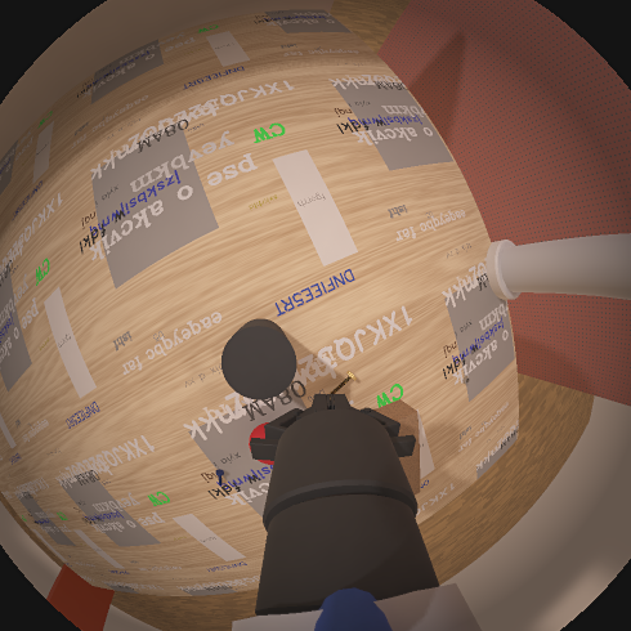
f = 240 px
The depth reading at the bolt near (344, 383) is 9.2 inches.
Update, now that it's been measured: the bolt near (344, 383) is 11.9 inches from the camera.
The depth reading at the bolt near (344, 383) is 11.9 inches.
